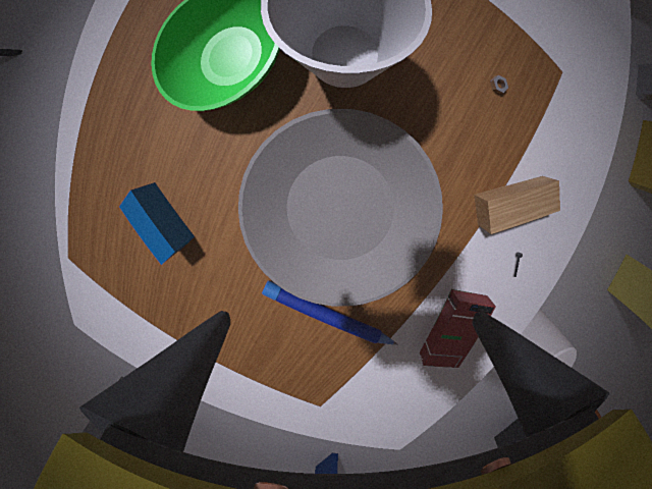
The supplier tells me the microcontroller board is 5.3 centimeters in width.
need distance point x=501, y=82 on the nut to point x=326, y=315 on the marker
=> 24.9 centimeters
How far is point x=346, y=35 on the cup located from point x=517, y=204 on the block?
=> 18 centimeters
